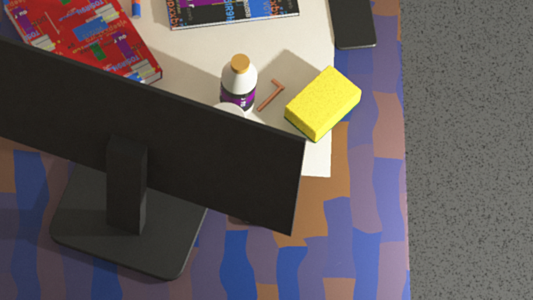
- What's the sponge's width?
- 0.08 m
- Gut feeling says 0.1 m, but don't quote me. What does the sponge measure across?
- 0.08 m
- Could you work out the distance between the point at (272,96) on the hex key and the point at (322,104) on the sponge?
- 0.09 m
